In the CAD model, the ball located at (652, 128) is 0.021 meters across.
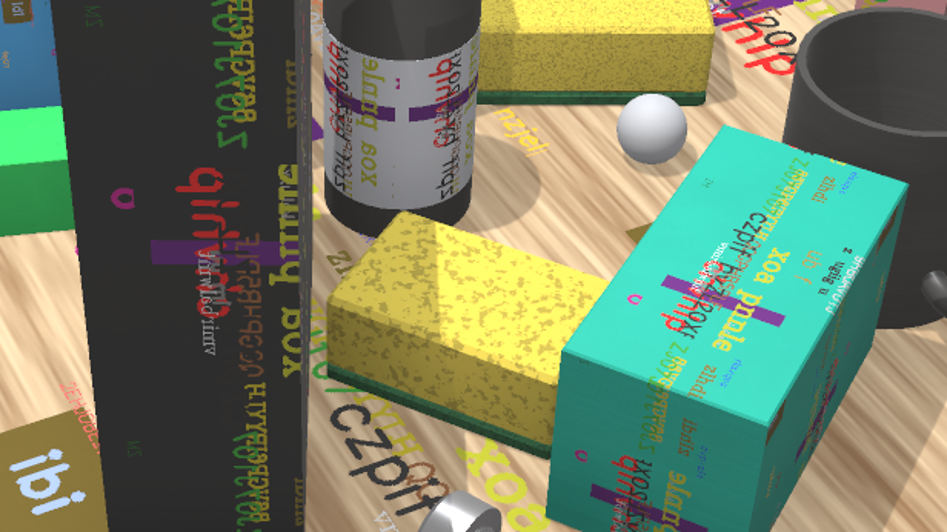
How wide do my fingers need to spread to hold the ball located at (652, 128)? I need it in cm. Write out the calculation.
Actual span ≈ 2.1 cm (as stated)
Answer: 2.1 cm
